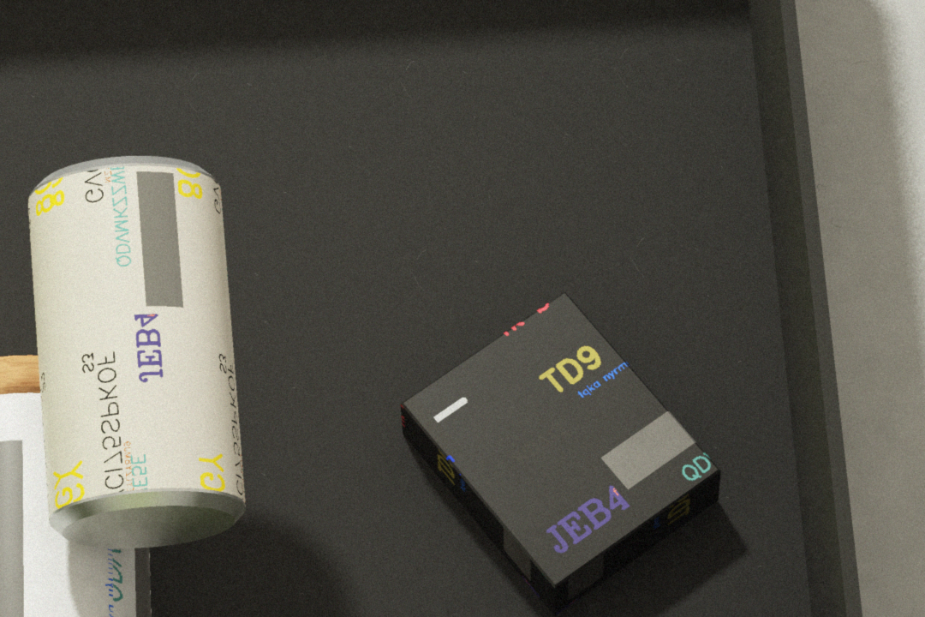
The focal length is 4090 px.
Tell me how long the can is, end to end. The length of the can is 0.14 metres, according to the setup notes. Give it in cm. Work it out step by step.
Actual size = 14.0 cm (given)
There's nothing to calculate: the length is 14.0 cm.
